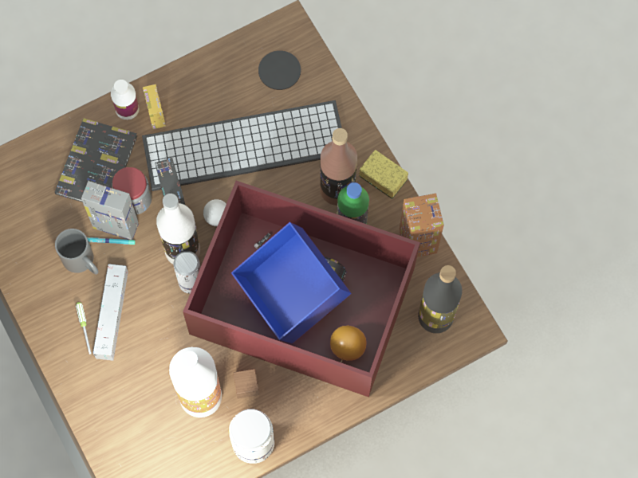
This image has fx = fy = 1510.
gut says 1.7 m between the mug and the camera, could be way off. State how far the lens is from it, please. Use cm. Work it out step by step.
Actual size ~ 6.6 cm
Edges: (61, 260), (90, 247)
Size in pixels = sqrt((90 - 61)**2 + (260 - 247)**2) = 32 px
Distance from the camera = focal length * actual size / size in pixels = 1510 * 6.6 / 32 = 311.4 cm
